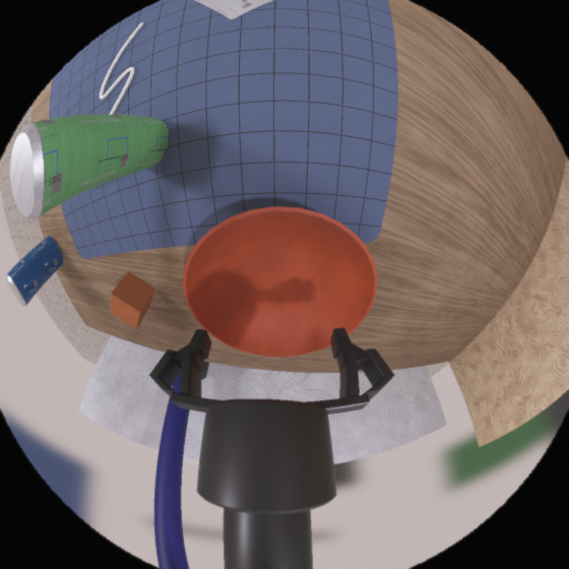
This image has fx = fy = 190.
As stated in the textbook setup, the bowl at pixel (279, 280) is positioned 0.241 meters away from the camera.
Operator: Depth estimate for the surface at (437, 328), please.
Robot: It's 0.346 meters away.
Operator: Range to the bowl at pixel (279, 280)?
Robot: I'll go with the given 0.241 meters.
